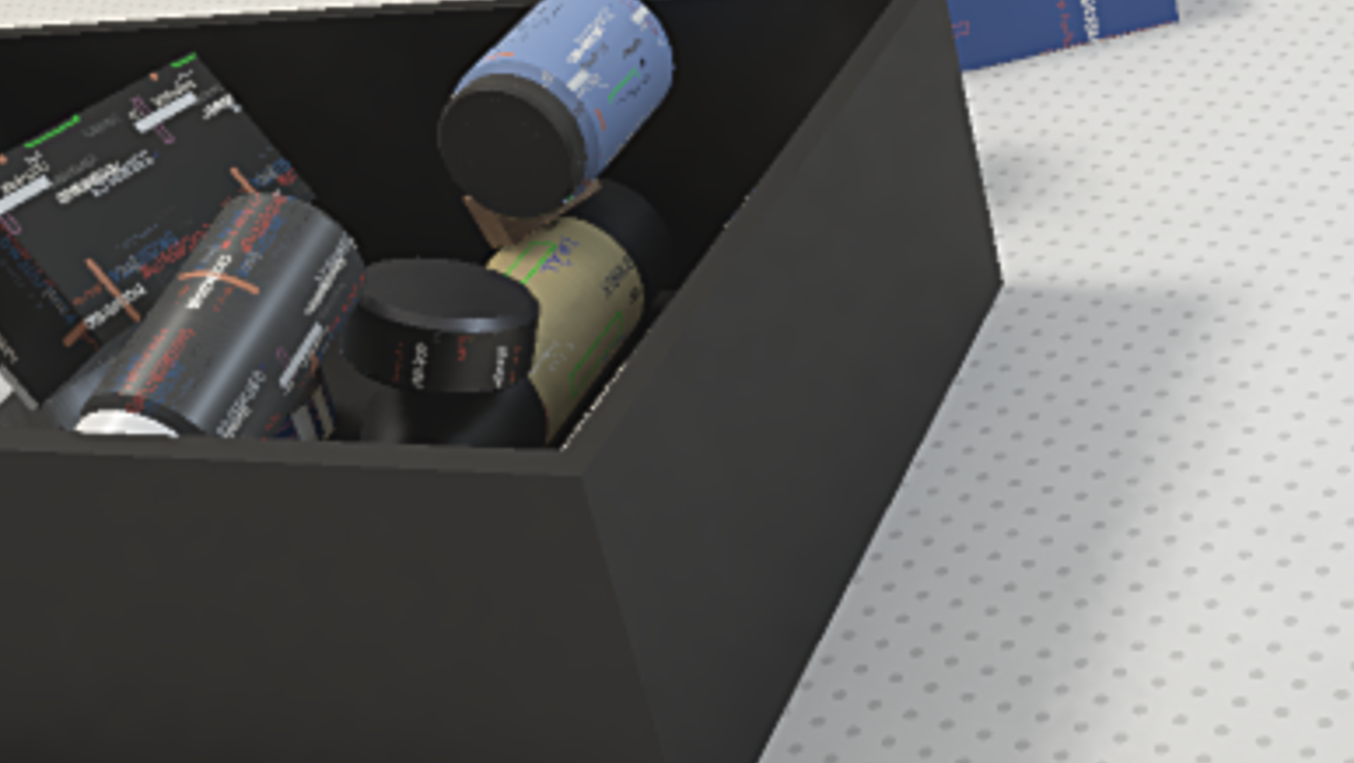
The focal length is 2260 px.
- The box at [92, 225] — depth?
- approximately 0.981 meters
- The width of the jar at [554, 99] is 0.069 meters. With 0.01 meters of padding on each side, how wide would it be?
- 0.089 meters
